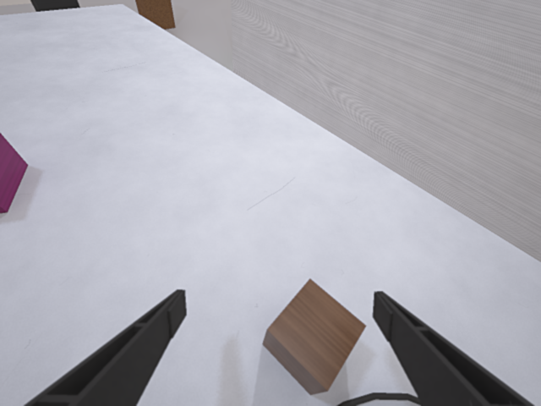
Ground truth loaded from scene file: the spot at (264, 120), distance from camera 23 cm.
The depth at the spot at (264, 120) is 23 cm.
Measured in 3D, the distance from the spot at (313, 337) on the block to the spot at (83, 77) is 31.2 cm.
